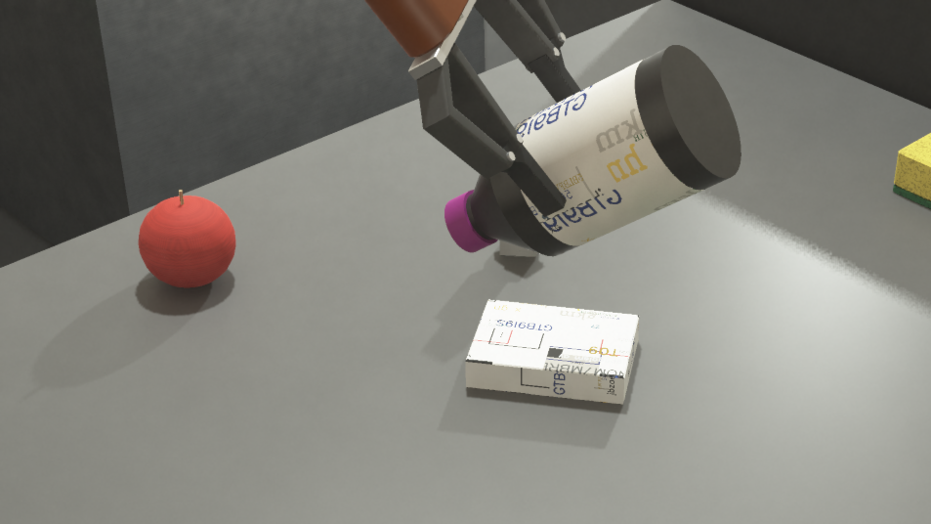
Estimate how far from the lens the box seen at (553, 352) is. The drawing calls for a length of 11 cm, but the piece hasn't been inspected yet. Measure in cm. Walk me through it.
True size ≈ 10.4 cm
Opposite edges: (472, 342), (633, 360)
Size in pixels = √((633 − 472)² + (360 − 342)²) = 162 px
Focal length ≈ 1710 px
Depth = focal length × true size / size in pixels = 1710 × 10.4 / 162 = 109.8 cm
